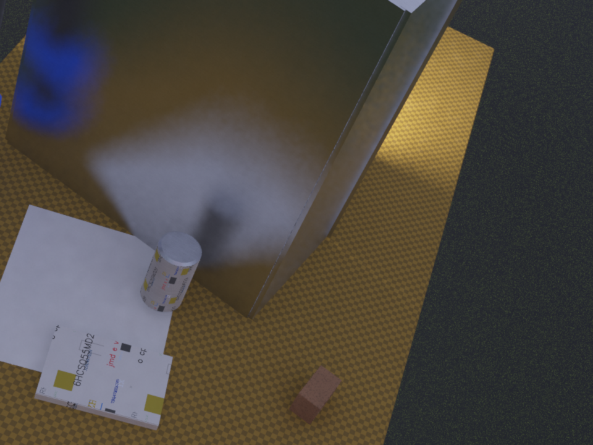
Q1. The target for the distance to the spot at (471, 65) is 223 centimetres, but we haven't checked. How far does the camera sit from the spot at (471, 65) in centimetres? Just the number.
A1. 235

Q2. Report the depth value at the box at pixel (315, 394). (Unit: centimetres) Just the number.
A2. 158

